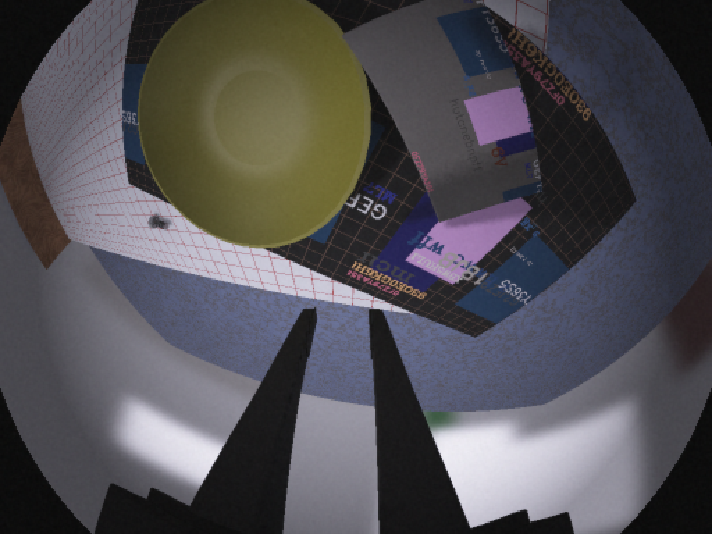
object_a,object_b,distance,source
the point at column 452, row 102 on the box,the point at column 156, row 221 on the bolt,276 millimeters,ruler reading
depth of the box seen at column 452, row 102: 48 millimeters.
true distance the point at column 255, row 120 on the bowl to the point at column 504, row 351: 2013 millimeters.
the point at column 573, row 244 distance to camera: 133 millimeters.
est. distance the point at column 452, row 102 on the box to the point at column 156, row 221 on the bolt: 276 millimeters.
